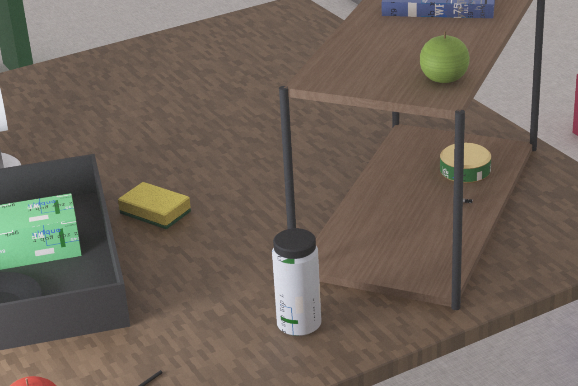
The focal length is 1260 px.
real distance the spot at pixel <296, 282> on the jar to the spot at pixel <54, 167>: 0.58 metres
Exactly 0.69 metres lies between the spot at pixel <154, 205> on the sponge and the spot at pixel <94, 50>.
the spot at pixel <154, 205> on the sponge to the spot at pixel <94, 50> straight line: 0.69 metres
